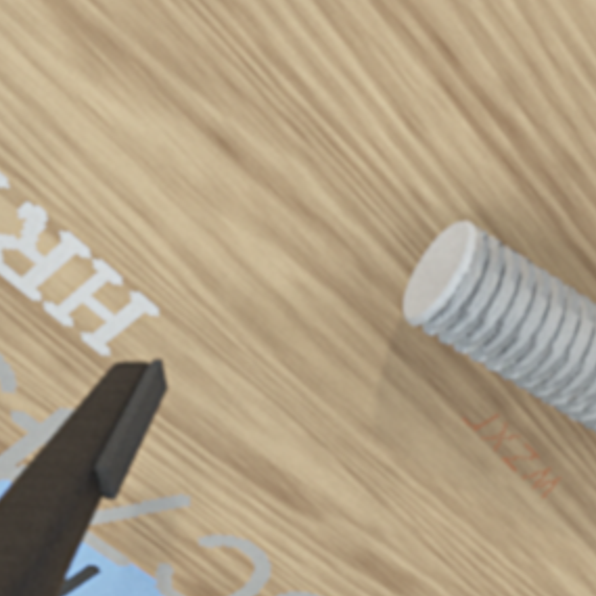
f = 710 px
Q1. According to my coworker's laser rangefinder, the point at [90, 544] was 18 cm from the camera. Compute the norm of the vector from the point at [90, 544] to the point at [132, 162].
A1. It comes to 9.8 cm.

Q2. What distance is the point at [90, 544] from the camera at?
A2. It's 18 cm away.

